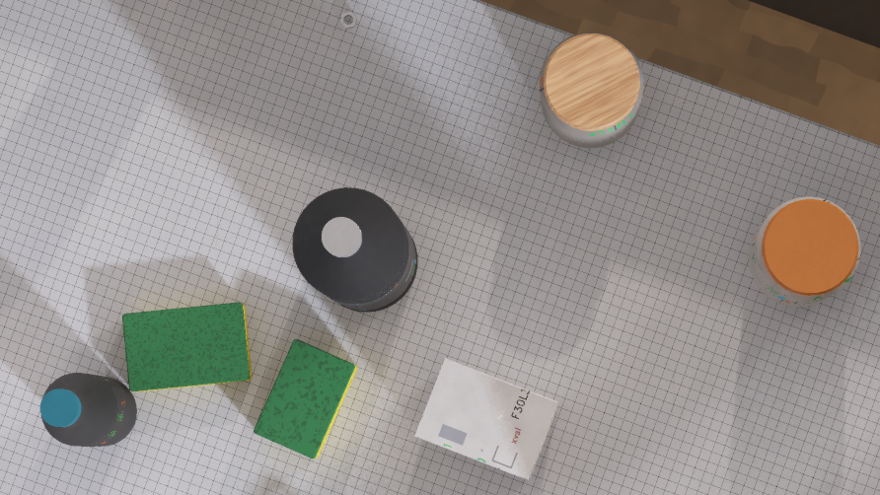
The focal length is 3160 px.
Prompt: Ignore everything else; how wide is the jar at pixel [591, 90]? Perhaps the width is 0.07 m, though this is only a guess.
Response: Approx. 0.08 m

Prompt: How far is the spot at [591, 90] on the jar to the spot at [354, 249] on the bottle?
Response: Approx. 0.29 m

